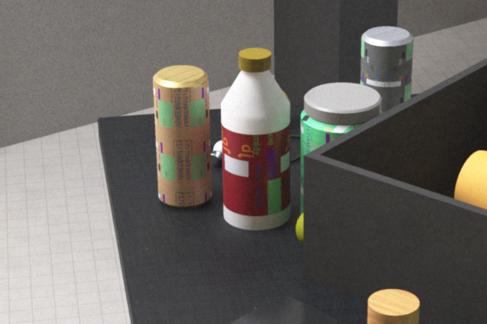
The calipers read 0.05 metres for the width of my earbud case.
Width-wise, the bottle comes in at 0.06 metres.
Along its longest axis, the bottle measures 0.17 metres.
